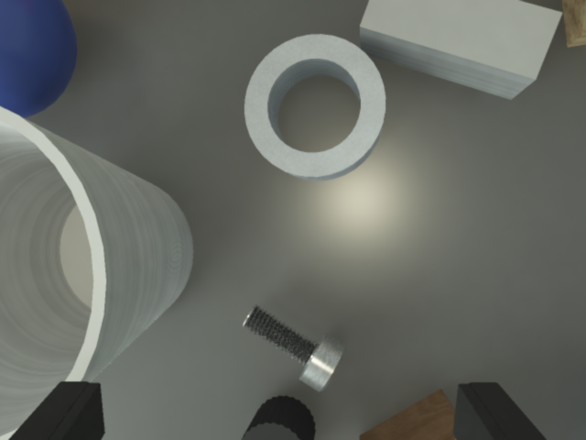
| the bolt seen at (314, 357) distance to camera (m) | 0.16 |
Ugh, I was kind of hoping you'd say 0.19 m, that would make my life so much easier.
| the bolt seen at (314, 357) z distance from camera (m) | 0.16 |
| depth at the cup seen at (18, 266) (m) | 0.17 |
